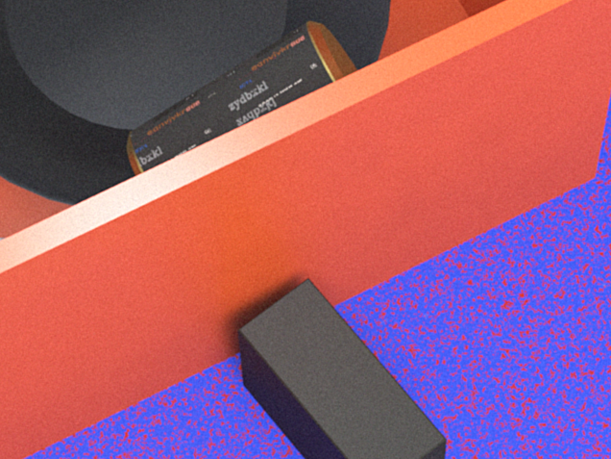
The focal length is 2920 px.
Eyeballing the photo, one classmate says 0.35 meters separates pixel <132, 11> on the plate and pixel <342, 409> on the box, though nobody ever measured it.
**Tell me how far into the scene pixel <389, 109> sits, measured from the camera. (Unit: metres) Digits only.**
1.28

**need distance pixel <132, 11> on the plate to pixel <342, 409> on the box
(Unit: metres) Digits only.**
0.28

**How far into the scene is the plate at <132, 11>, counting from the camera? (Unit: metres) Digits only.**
1.51

